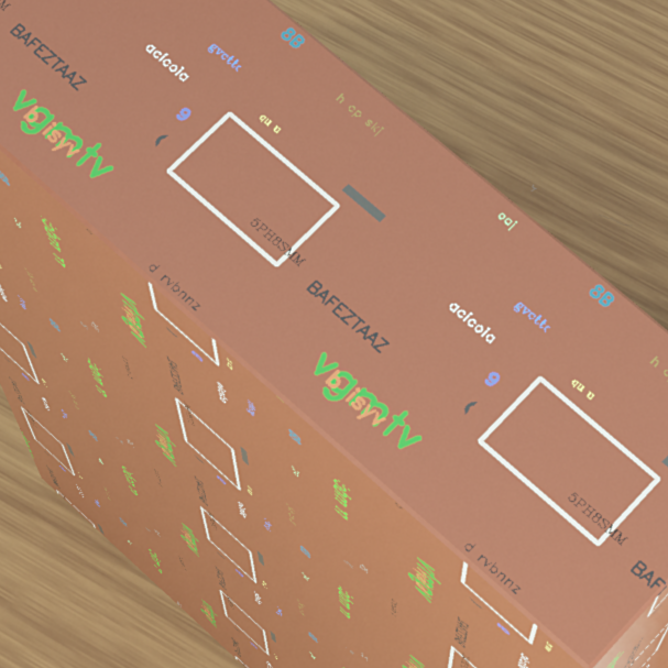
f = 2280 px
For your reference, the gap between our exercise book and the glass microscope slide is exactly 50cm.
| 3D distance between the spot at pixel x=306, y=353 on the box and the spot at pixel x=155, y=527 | 23cm |
